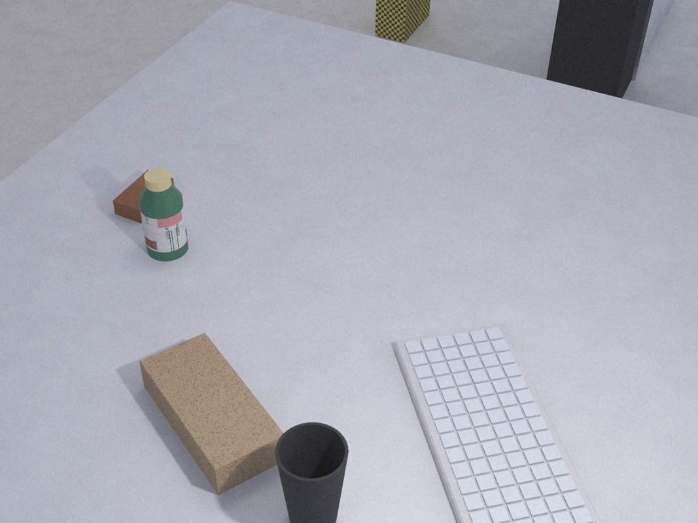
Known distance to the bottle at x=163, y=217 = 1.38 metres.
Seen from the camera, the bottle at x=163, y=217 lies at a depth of 1.38 metres.
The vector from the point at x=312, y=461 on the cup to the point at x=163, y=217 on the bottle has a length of 0.461 metres.
